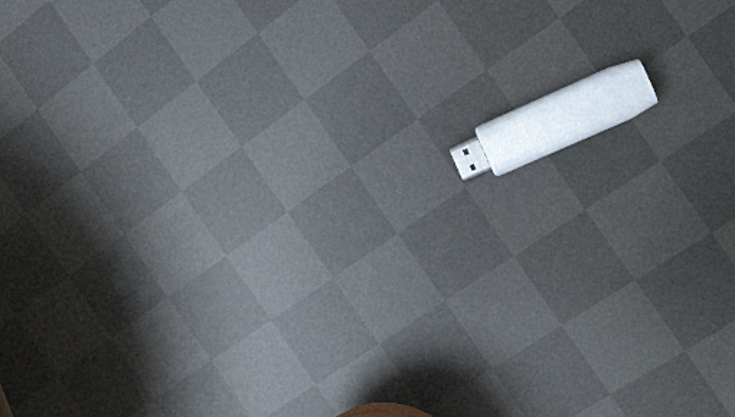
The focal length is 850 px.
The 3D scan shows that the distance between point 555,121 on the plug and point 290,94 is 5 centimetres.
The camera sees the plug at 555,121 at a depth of 15 centimetres.
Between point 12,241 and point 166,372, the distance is 4 centimetres.
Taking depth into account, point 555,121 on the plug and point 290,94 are 5 centimetres apart.
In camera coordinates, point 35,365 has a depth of 18 centimetres.
